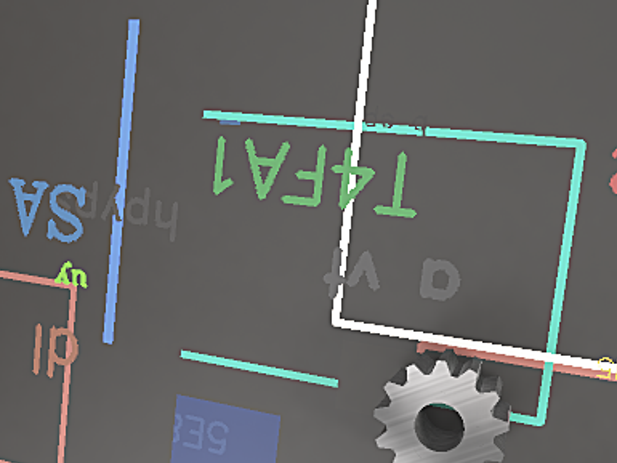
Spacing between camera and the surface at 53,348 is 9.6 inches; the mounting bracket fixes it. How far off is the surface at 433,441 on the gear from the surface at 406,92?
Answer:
Approximately 4.2 inches.
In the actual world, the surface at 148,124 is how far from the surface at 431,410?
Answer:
Approximately 5.4 inches.
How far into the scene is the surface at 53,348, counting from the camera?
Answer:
9.6 inches.
